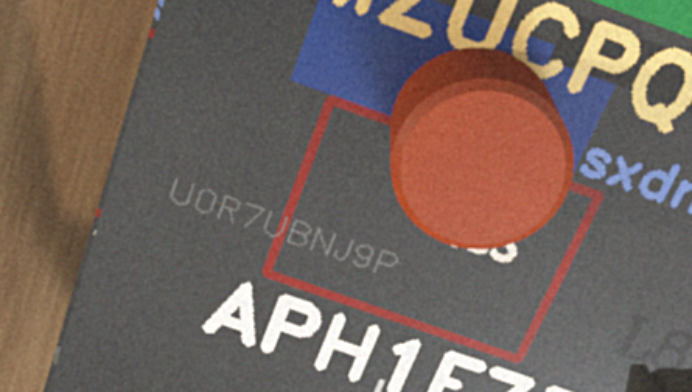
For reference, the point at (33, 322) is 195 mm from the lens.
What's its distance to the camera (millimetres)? 195 mm
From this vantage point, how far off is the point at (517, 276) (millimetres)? 154 mm
